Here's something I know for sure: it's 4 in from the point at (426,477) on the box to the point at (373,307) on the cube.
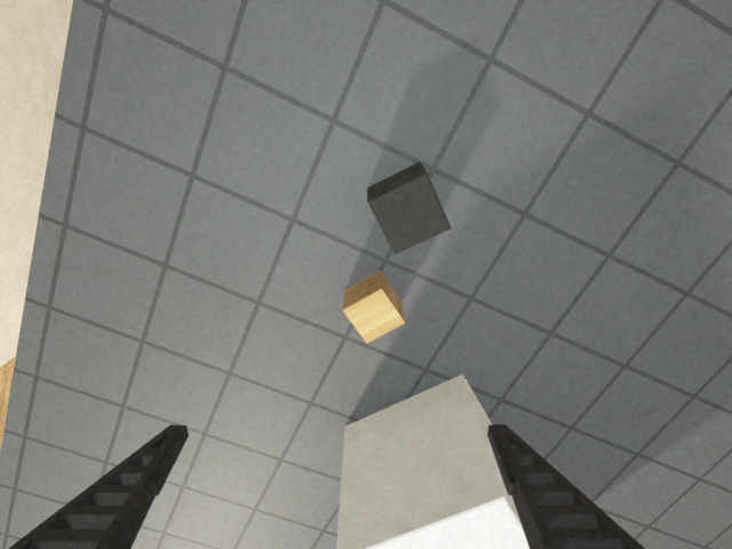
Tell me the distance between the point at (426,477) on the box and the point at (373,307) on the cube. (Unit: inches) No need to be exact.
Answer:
4
